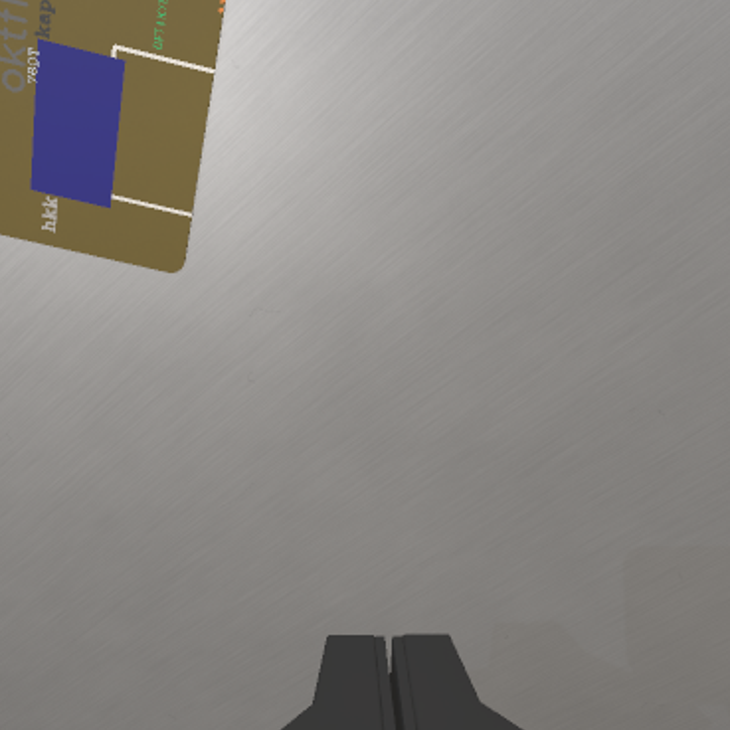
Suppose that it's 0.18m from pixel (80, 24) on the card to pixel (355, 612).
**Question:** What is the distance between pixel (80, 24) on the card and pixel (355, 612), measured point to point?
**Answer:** I'll go with the given 0.18m.

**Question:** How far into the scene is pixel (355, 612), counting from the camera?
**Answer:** 0.233m.

